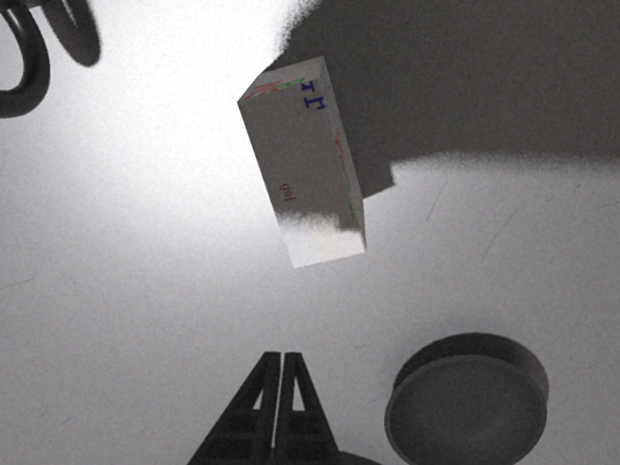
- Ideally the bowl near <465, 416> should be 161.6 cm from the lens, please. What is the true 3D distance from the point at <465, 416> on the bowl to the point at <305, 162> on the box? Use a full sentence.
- The Euclidean distance from the point at <465, 416> on the bowl to the point at <305, 162> on the box measures 19.6 cm.
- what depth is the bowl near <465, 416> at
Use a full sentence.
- The distance between the lens and the bowl near <465, 416> is 32.8 cm.
